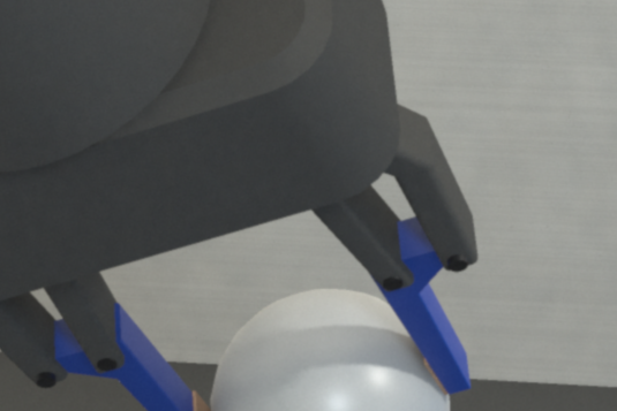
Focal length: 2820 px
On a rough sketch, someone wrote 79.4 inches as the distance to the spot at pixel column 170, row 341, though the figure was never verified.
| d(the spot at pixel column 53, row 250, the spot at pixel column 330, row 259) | 34.9 inches |
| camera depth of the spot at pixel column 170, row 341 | 58.3 inches |
